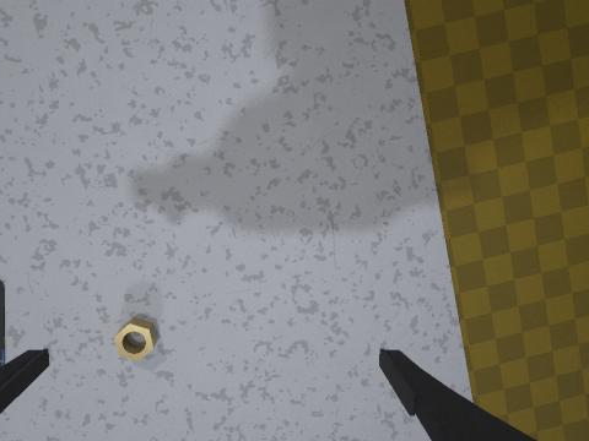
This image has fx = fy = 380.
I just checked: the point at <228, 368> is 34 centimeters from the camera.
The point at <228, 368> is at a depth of 34 centimeters.
